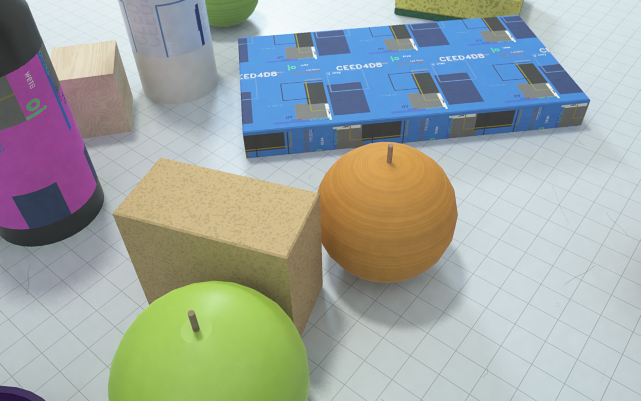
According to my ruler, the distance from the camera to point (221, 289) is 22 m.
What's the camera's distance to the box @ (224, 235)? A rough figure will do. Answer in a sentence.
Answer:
That's 23 centimetres.
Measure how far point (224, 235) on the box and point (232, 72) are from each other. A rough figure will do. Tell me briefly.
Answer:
Around 26 centimetres, point to point.
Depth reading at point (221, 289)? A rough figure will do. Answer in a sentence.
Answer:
22 m can't be right. It looks like about 22 centimetres.
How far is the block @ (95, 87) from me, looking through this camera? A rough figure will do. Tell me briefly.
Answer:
Roughly 37 centimetres.
